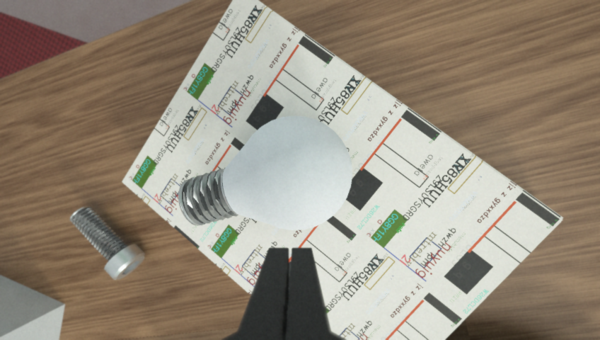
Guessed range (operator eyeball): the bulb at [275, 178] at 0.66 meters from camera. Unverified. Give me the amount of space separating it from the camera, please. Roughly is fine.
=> 0.13 meters
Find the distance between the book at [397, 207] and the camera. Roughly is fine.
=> 0.17 meters
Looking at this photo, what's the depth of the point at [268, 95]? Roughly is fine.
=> 0.19 meters
